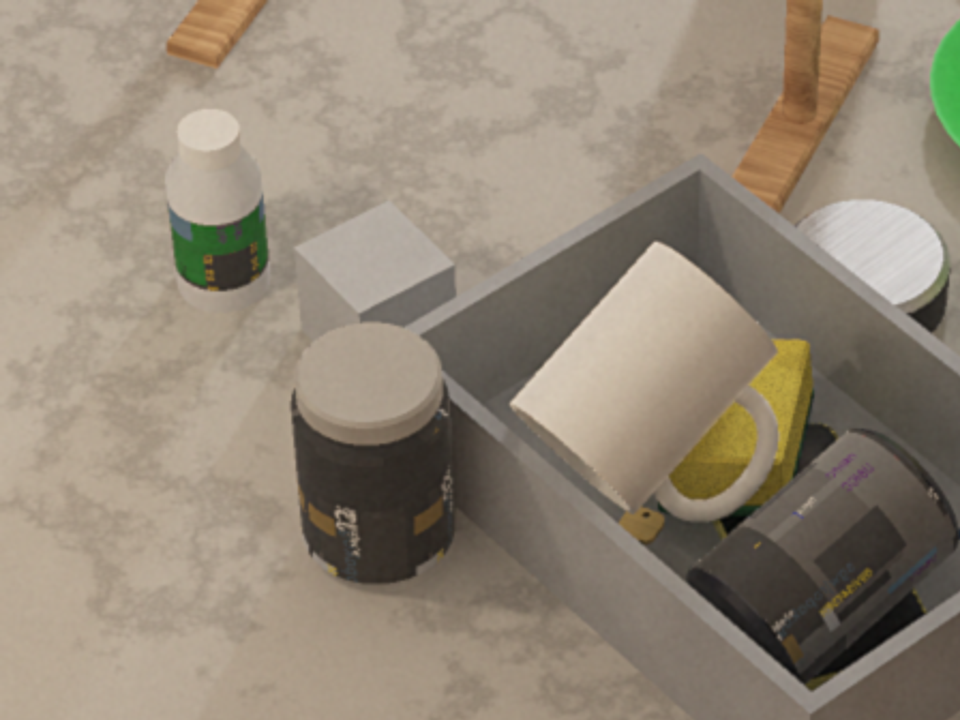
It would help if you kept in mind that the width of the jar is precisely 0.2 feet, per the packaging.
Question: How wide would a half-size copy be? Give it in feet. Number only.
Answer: 0.1

